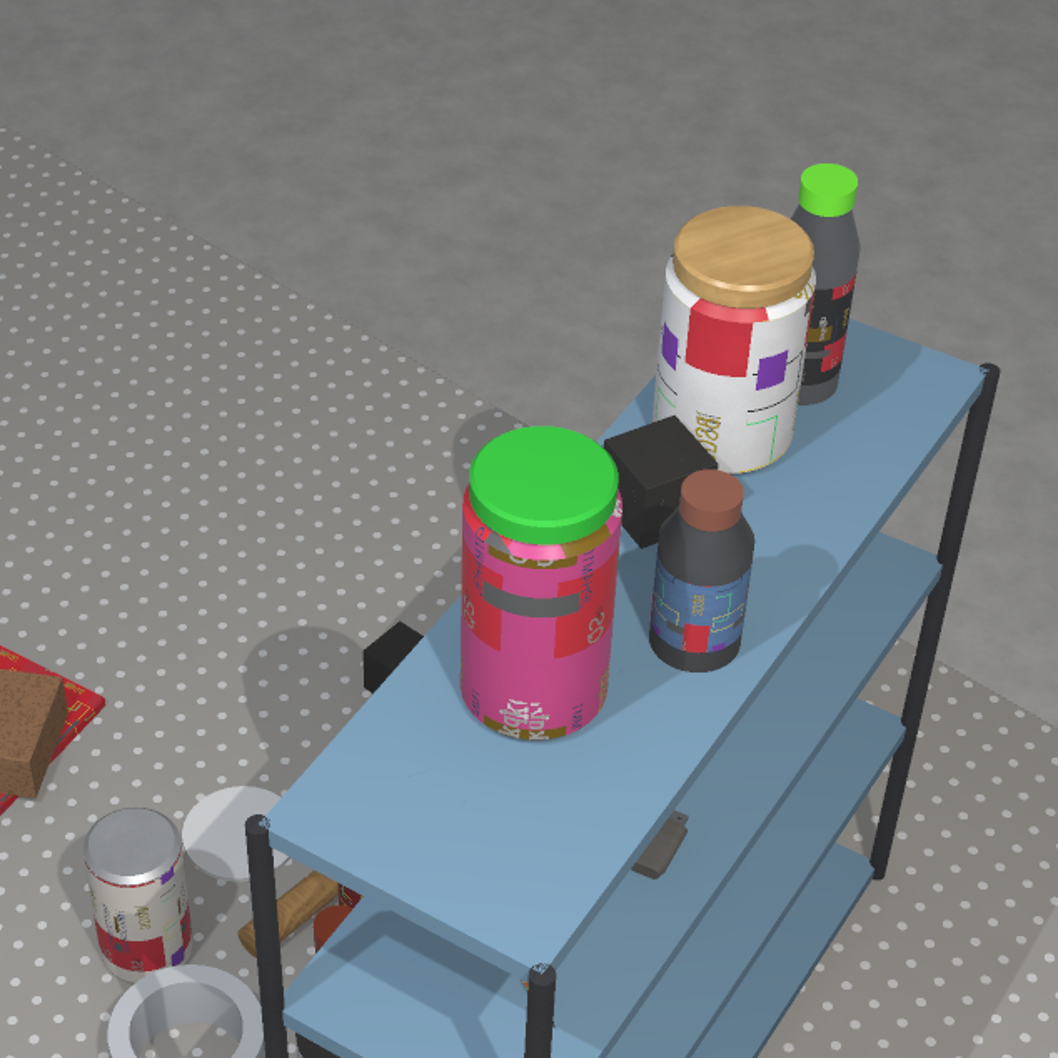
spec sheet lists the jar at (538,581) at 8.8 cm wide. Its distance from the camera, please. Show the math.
True size = 8.8 cm (as stated)
Endpoints: (463, 581), (615, 583)
Apparent size = sqrt((615 - 463)^2 + (583 - 581)^2) = 152 px
Focal length ≈ 2340 px
Distance = focal length * true size / apparent size = 2340 * 8.8 / 152 = 135.5 cm
